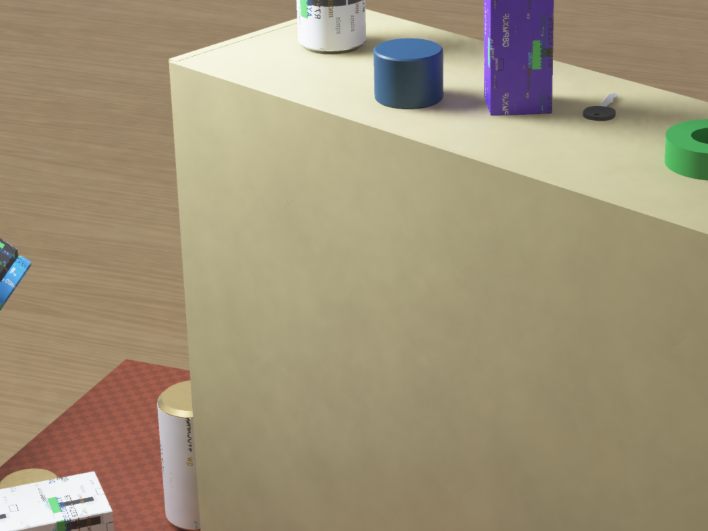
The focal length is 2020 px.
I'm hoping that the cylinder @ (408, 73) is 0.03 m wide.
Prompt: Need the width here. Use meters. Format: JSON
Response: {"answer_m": 0.05}

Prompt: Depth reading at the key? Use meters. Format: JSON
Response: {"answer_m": 1.44}

